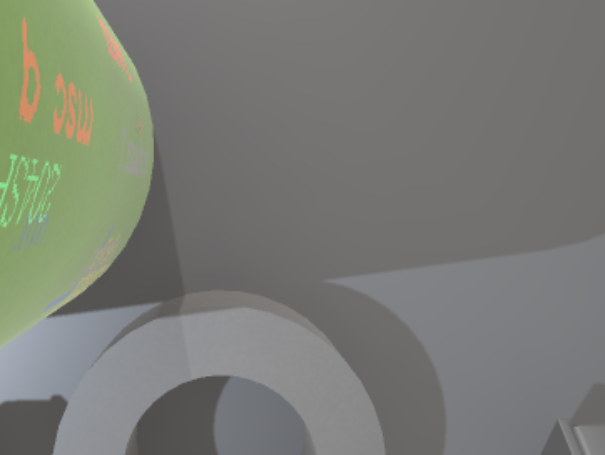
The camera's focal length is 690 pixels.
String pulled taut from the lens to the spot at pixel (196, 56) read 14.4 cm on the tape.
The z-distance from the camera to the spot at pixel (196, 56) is 14.4 cm.
